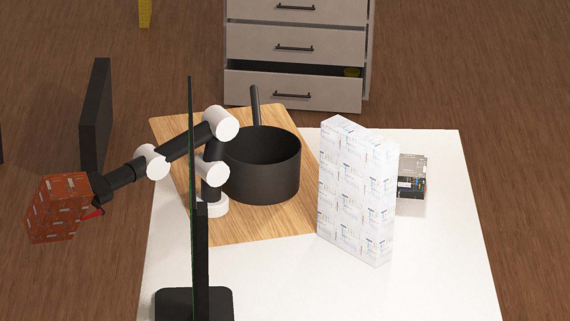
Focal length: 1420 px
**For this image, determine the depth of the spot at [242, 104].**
5.6 m

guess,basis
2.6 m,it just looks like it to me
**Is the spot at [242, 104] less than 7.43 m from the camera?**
Yep

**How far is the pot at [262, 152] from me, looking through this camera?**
3.6 m

